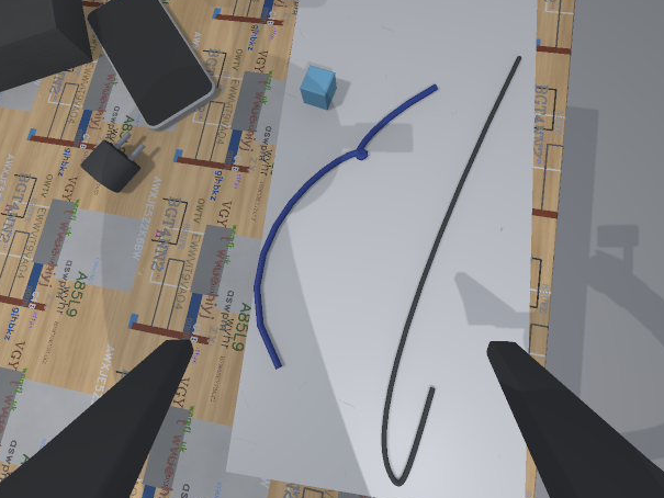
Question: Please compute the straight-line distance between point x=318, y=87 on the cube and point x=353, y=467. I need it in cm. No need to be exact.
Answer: Approximately 31 cm.

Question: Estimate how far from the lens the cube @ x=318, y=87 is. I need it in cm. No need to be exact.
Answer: Depth: 29 cm.

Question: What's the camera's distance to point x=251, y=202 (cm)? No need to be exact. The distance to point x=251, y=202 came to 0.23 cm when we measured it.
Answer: Roughly 31 cm. The 0.23 cm figure must have the wrong number or unit.

